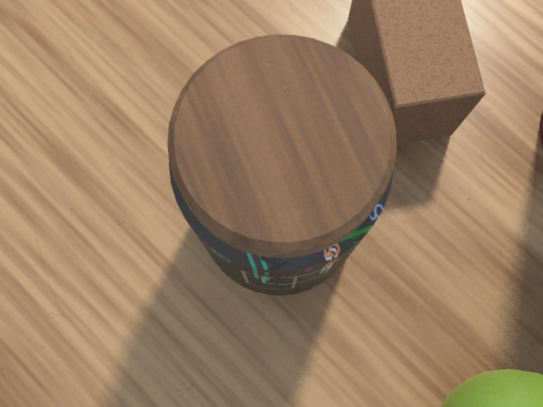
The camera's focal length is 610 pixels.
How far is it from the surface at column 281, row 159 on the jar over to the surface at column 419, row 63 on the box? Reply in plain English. The Euclidean distance from the surface at column 281, row 159 on the jar to the surface at column 419, row 63 on the box measures 97 mm.
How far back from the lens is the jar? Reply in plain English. The distance from the camera to the jar is 158 mm.
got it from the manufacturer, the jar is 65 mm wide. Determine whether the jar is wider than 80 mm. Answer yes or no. no
